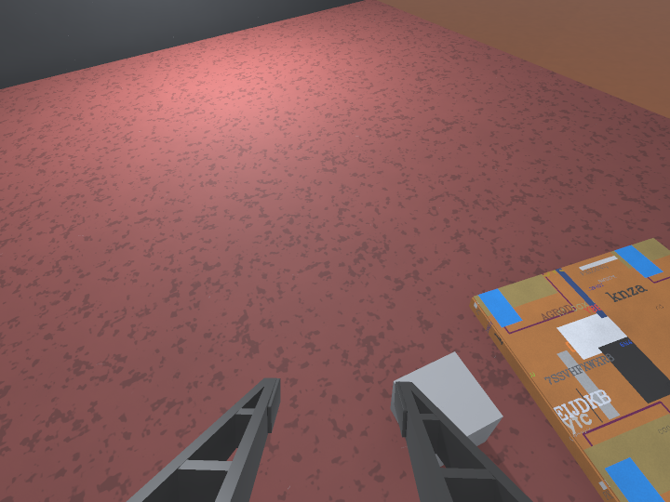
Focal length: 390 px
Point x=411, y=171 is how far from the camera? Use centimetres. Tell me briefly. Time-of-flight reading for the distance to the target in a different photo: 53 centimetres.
42 centimetres, roughly.

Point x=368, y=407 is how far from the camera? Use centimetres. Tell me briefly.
About 25 centimetres from the camera.

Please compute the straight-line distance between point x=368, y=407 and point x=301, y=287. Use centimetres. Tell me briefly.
roughly 11 centimetres

